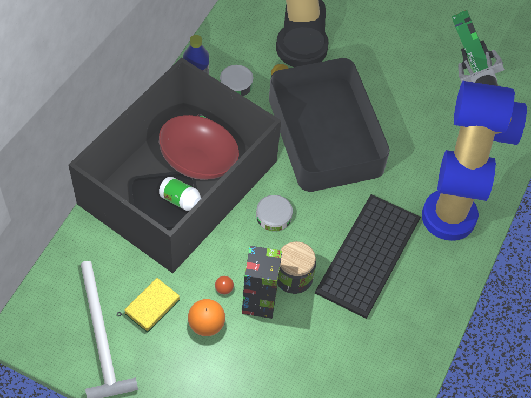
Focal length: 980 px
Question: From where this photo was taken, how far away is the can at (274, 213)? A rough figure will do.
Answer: About 2.3m.

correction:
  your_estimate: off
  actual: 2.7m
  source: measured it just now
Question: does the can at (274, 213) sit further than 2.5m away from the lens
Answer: Yes.

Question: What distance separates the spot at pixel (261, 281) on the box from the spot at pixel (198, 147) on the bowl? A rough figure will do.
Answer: About 0.5m.

